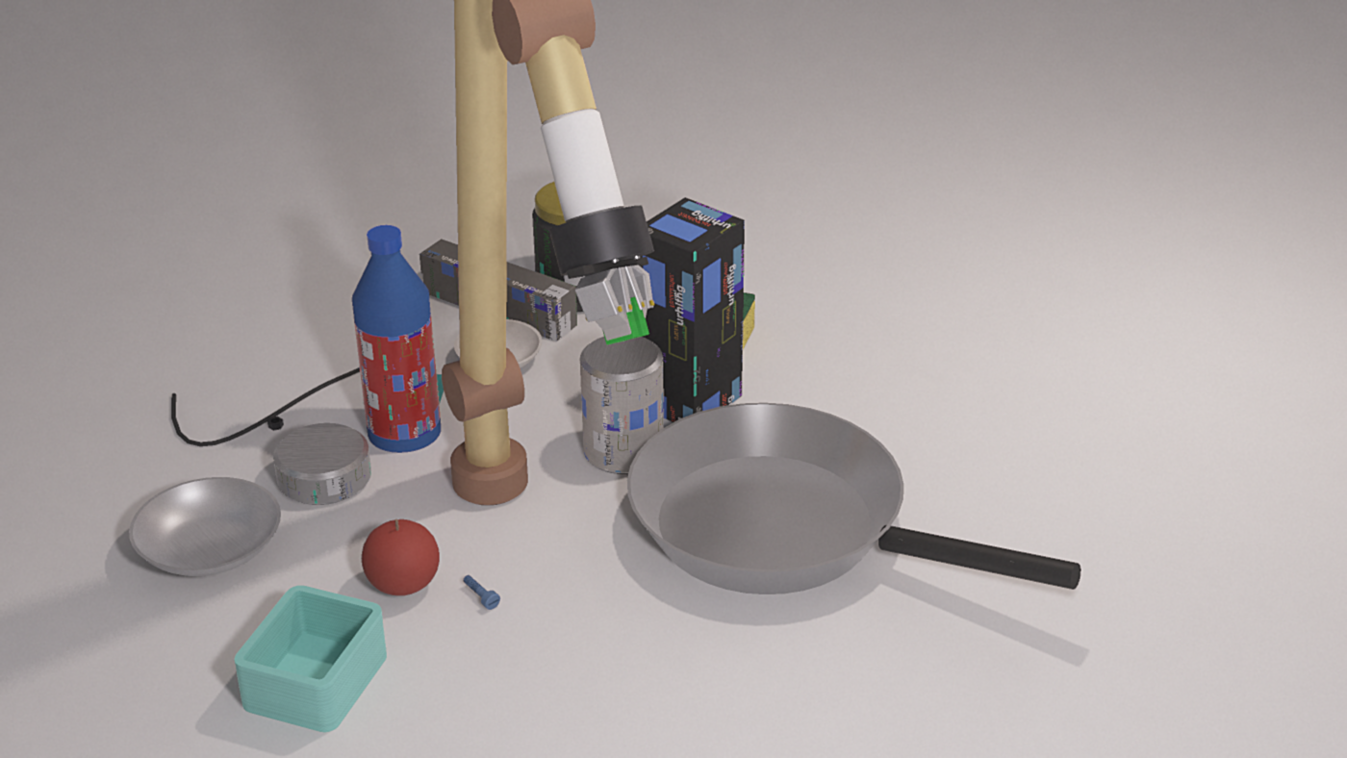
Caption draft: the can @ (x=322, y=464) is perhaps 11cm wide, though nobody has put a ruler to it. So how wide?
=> 8cm.
